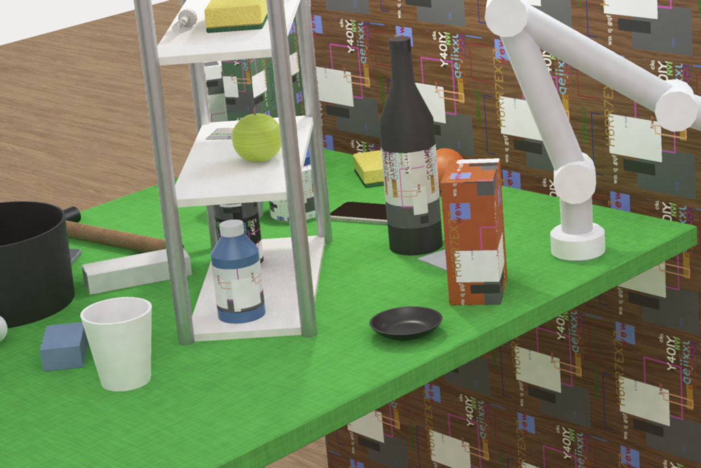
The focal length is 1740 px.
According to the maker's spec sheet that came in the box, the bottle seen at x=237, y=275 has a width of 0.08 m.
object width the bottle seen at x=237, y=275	0.08 m
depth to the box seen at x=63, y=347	2.84 m
